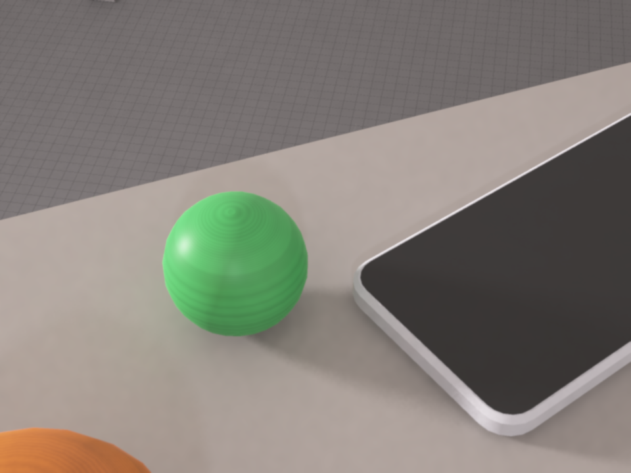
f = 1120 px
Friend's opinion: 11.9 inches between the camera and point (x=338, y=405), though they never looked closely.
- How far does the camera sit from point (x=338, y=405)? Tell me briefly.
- The range from the camera to point (x=338, y=405) is 11.8 inches.
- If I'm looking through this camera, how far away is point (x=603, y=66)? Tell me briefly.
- Point (x=603, y=66) is at a depth of 83.8 inches.
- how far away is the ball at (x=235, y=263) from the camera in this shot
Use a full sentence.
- The camera sees the ball at (x=235, y=263) at a depth of 11.4 inches.
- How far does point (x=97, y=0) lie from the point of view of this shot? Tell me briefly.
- The depth at point (x=97, y=0) is 90.4 inches.
